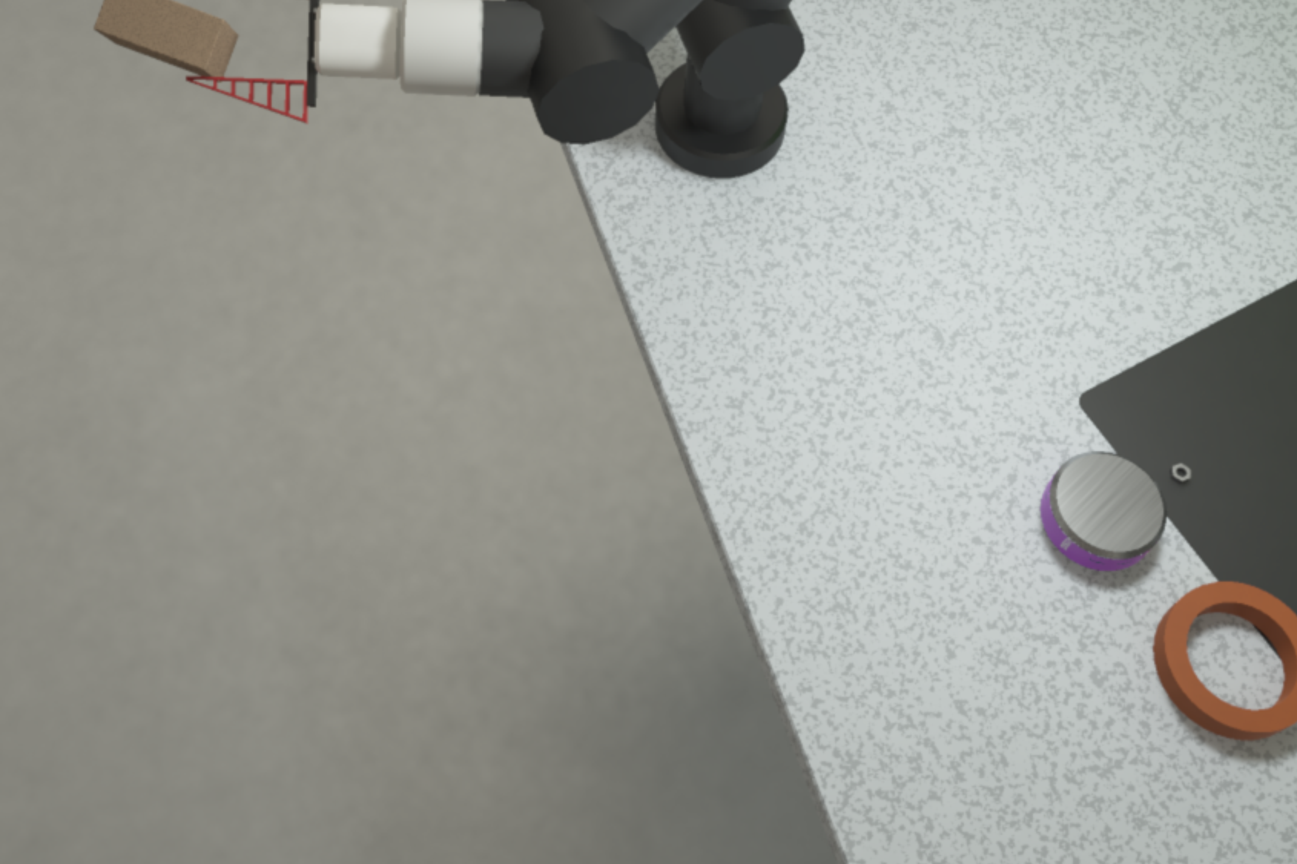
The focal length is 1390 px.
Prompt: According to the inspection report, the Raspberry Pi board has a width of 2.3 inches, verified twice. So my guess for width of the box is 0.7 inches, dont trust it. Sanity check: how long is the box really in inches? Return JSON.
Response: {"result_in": 3.5}

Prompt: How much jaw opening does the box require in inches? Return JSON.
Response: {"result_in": 1.6}

